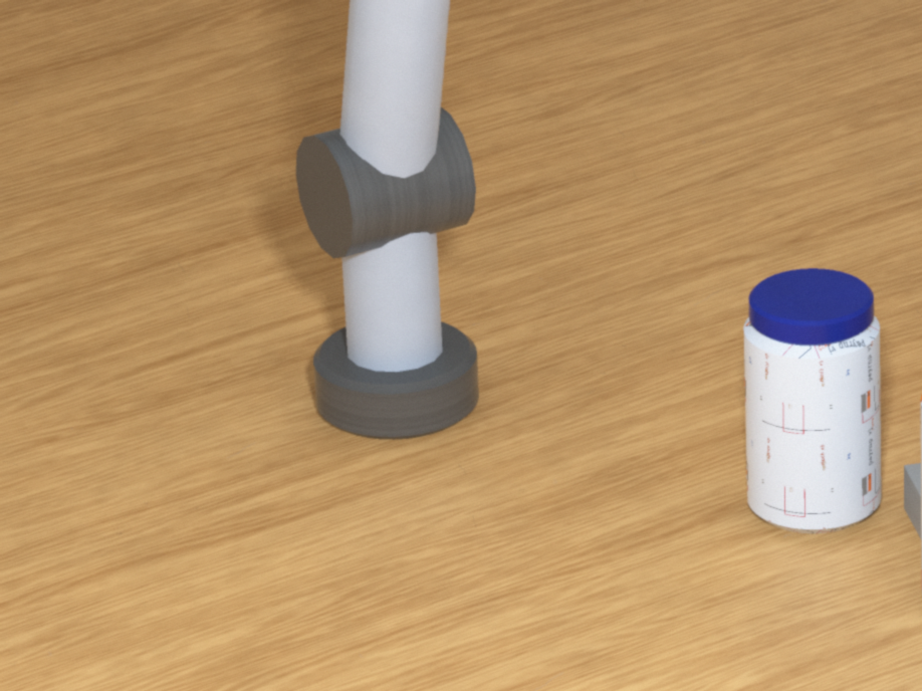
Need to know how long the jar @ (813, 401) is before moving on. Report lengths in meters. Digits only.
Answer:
0.14
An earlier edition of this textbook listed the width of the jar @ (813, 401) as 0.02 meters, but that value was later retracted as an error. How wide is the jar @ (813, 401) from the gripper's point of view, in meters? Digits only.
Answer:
0.07
